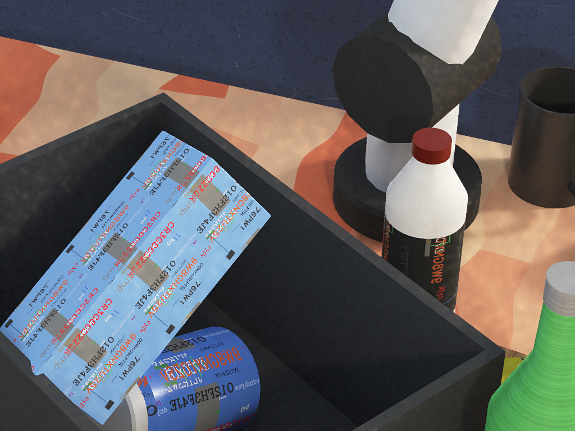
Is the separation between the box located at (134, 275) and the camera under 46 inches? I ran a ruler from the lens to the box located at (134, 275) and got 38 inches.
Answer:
Yes.
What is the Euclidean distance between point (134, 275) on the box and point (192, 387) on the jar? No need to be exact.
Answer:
Approx. 4 inches.
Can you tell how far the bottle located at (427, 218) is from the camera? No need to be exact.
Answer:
Approx. 44 inches.
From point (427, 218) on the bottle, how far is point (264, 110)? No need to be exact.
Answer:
Approx. 12 inches.
